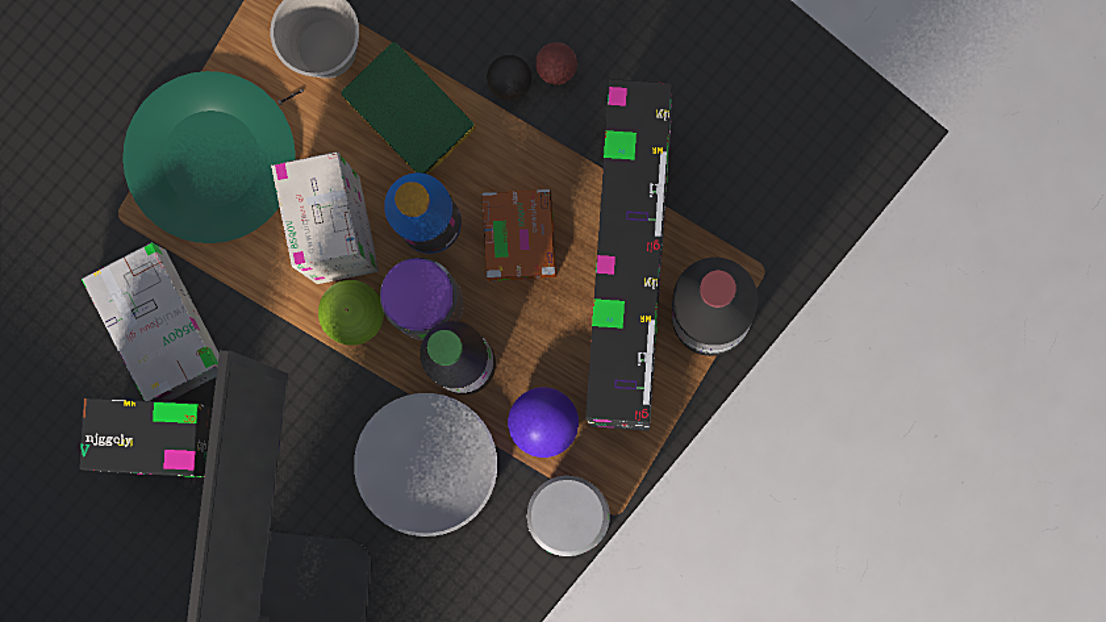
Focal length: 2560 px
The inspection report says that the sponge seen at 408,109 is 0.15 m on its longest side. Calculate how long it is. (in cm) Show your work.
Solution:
Physical size = 15.0 cm (as stated)
Answer: 15.0 cm
